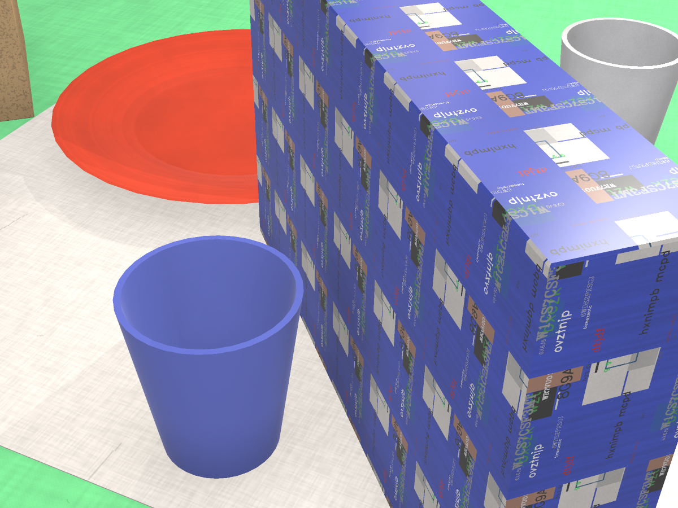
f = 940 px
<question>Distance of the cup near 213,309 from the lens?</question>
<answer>43.6 cm, roughly.</answer>
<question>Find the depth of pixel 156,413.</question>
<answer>Depth: 40.2 cm.</answer>
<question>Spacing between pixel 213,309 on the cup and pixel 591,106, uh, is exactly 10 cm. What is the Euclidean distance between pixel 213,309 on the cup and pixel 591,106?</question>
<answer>I'll go with the given 10 cm.</answer>
